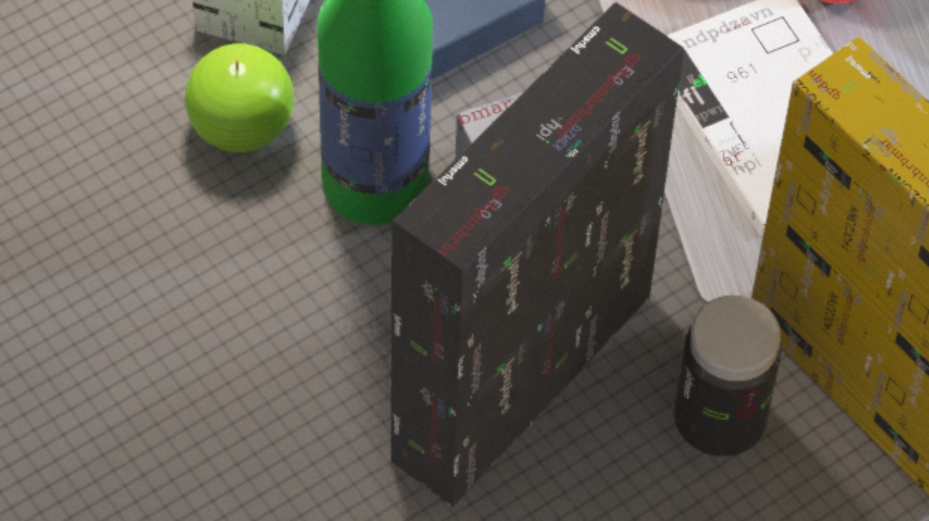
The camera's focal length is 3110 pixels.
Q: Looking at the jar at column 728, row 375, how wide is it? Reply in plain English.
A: Measured across, the jar at column 728, row 375 comes to 0.06m.
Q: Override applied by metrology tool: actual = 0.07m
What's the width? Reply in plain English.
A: The width of the jar at column 728, row 375 is 0.07m.
